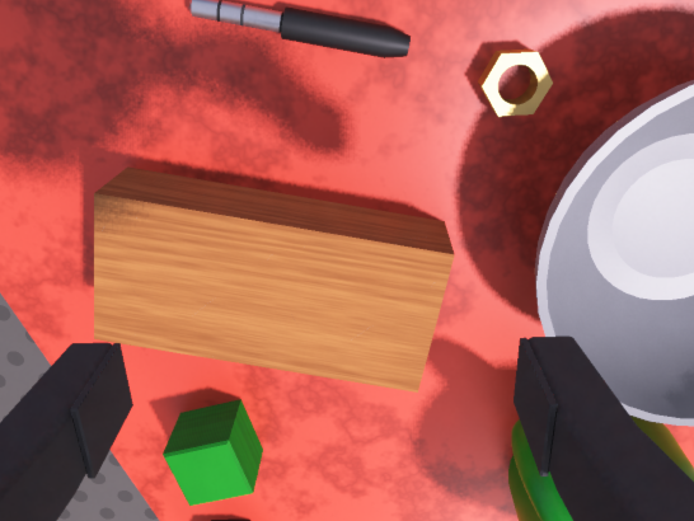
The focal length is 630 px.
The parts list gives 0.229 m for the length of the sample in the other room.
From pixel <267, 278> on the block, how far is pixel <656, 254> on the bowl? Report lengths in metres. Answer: 0.141 m
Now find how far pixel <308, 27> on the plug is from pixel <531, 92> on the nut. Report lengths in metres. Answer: 0.075 m
